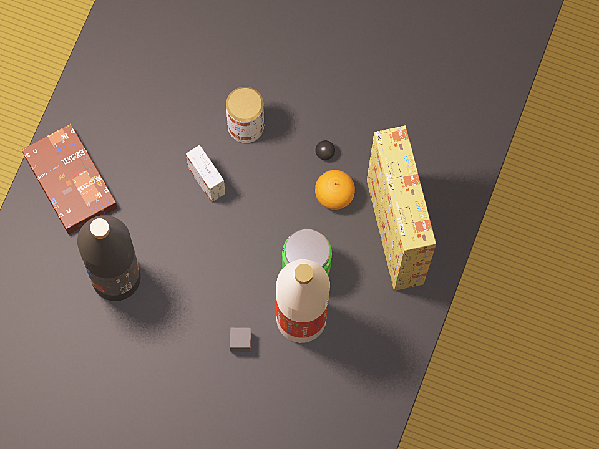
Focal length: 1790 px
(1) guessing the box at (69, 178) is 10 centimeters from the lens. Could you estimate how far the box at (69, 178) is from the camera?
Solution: 319 centimeters
